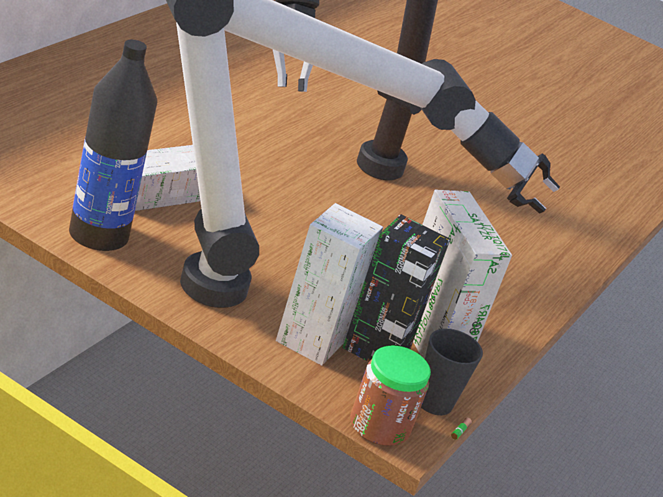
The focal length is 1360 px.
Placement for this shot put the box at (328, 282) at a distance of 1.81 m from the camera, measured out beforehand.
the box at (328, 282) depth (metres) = 1.81
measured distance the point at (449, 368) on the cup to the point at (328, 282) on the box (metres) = 0.2
